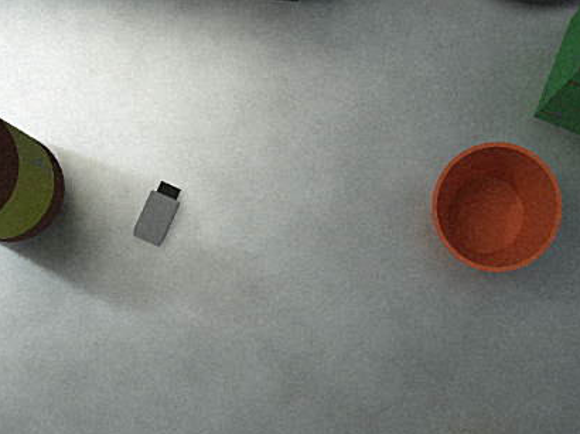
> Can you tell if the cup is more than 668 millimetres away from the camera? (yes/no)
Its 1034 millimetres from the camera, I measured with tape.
yes
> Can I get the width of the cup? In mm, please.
approximately 83 millimetres
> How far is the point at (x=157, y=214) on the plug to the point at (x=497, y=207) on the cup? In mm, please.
approximately 234 millimetres
